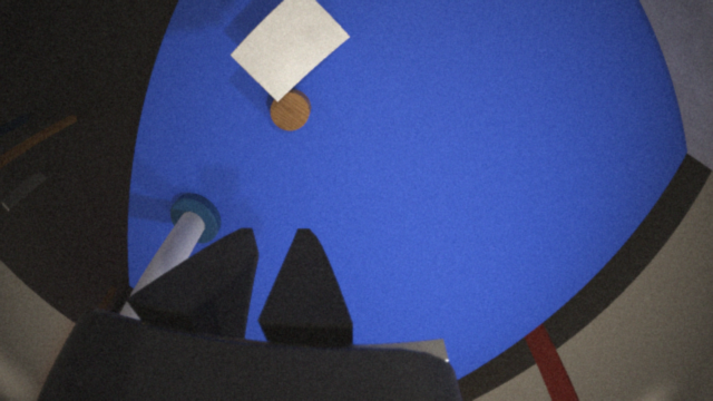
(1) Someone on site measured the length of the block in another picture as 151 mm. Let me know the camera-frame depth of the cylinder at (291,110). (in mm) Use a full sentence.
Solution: The camera is separated from the cylinder at (291,110) by 317 mm.
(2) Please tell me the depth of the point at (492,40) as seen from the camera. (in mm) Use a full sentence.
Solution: Relative to the camera, the point at (492,40) sits at a depth of 297 mm.
